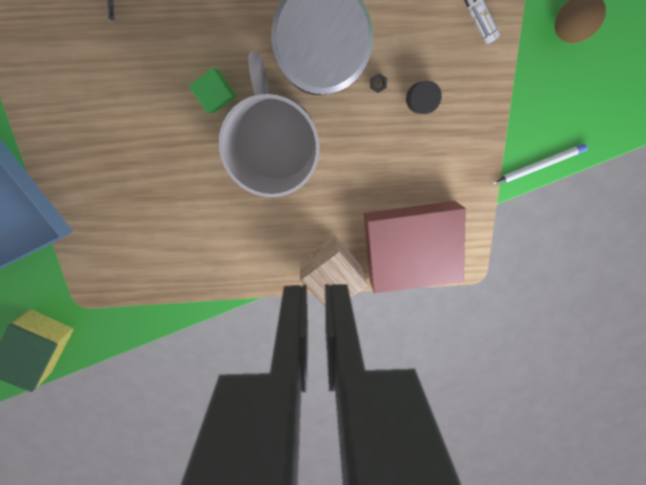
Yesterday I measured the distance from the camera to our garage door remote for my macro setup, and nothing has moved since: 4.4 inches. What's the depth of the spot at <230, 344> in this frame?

roughly 56.6 inches

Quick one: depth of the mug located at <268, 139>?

roughly 15 inches

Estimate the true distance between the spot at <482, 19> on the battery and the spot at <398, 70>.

roughly 3.4 inches

